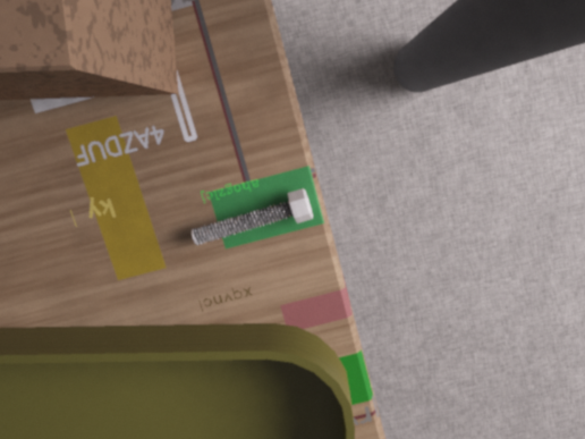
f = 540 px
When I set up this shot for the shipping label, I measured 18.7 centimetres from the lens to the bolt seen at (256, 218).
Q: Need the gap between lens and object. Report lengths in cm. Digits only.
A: 18.7
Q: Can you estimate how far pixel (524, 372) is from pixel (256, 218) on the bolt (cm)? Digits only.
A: 106.1
